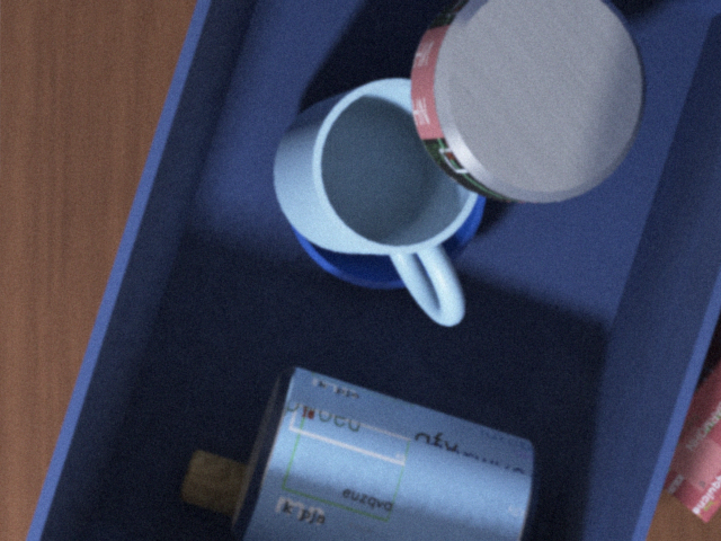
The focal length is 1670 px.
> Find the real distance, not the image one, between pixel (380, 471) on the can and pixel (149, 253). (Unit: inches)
Estimated: 4.8 inches.
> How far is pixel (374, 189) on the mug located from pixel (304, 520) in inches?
Straight line: 5.9 inches.
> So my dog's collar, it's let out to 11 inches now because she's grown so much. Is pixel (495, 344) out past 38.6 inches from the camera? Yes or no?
no
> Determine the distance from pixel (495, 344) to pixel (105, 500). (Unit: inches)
Around 7.3 inches.
